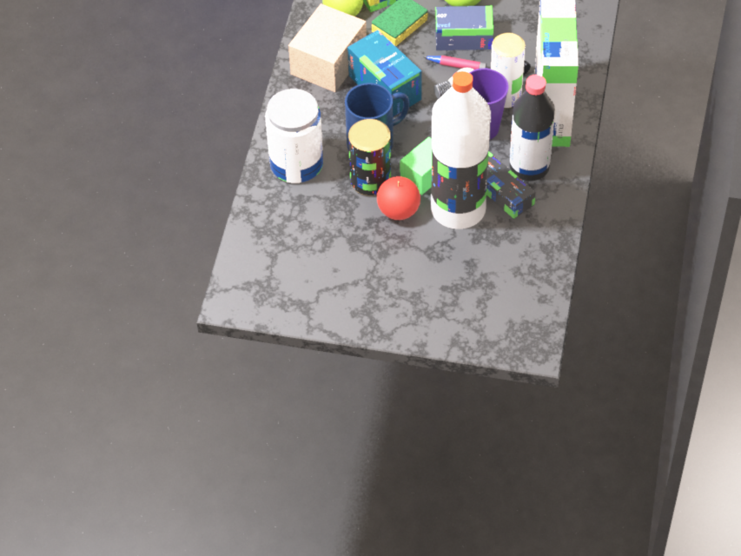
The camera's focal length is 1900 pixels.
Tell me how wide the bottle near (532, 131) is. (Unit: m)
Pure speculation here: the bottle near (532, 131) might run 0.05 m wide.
about 0.06 m

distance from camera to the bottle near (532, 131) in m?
about 3 m

